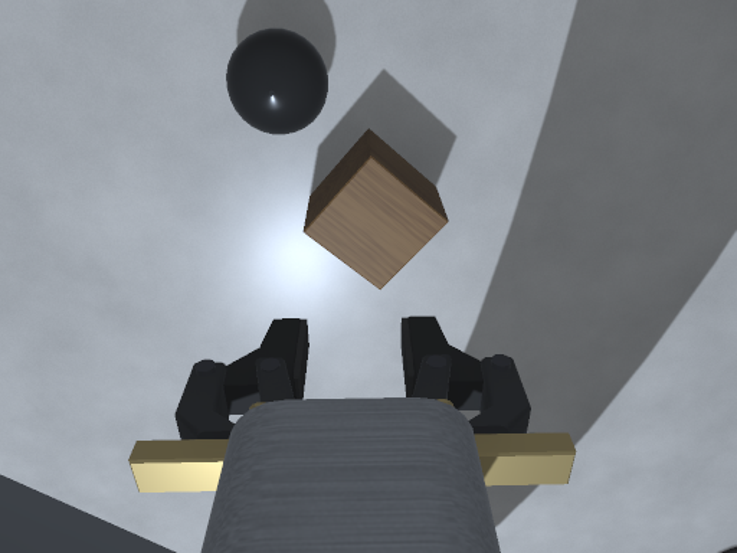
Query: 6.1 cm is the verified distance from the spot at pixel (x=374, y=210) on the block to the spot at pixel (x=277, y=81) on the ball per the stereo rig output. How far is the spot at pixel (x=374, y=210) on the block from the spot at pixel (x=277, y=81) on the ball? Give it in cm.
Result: 6.1cm
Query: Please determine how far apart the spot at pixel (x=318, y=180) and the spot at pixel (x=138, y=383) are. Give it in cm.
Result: It comes to 15.8cm.
